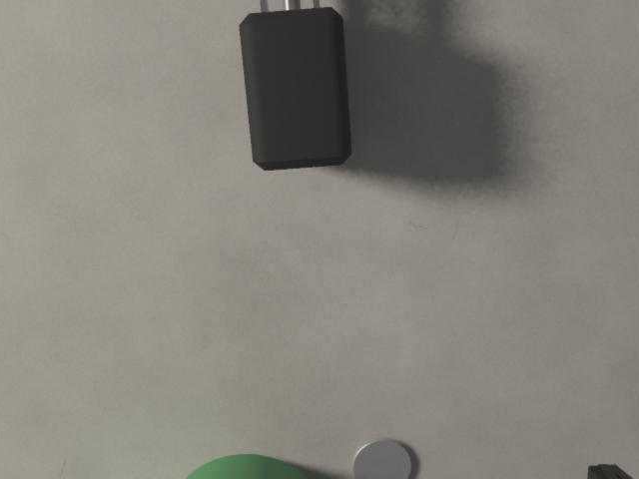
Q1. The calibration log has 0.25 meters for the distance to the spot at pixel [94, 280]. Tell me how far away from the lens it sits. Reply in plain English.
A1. The spot at pixel [94, 280] is at a depth of 0.25 meters.

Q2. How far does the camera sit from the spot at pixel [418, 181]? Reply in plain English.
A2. The depth of the spot at pixel [418, 181] is 0.242 meters.

